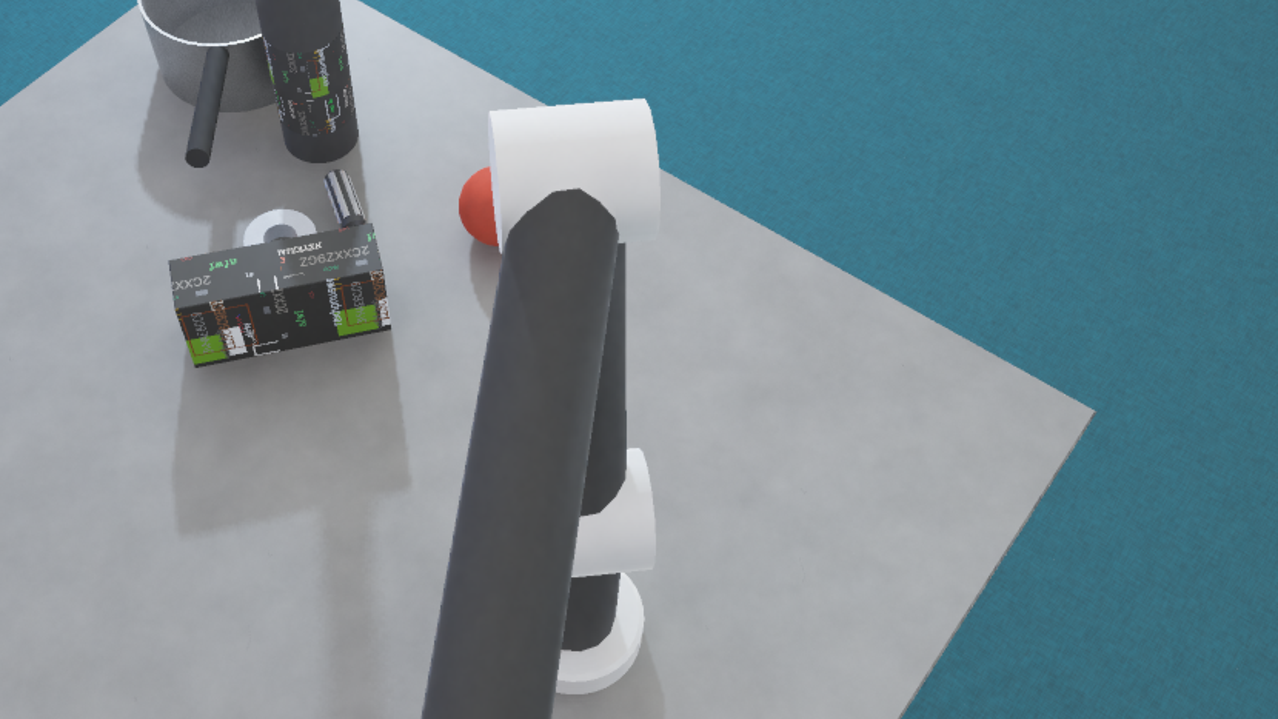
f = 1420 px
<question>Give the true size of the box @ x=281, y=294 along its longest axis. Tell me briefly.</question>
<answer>Roughly 0.18 metres at its longest.</answer>
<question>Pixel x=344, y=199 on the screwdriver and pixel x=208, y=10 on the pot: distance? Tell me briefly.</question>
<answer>Roughly 0.33 metres.</answer>
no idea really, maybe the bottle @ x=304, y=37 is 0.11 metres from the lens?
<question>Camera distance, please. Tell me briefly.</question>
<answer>Somewhere near 1.29 metres.</answer>
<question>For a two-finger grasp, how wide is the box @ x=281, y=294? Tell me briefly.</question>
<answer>roughly 0.1 metres</answer>
